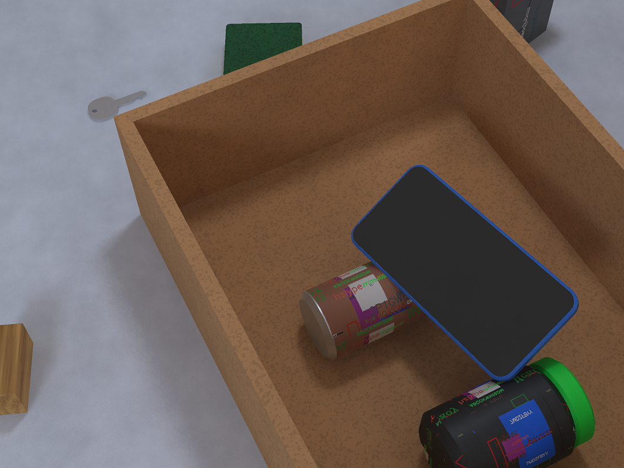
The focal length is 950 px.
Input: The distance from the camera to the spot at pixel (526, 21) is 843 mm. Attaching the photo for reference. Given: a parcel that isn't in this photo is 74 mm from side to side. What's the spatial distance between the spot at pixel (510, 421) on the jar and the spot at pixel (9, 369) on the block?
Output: roughly 343 mm
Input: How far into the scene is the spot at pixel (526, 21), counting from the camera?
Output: 843 mm
